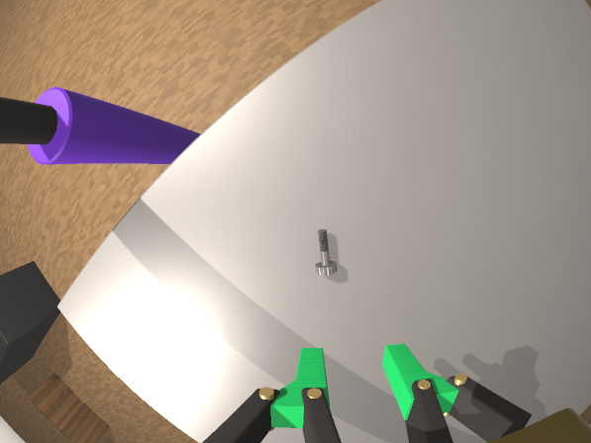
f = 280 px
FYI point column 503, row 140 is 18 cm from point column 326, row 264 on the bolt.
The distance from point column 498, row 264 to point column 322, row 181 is 17 cm.
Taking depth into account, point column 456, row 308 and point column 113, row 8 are 124 cm apart.
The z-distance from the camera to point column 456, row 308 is 21 cm.
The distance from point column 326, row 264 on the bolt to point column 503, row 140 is 18 cm.
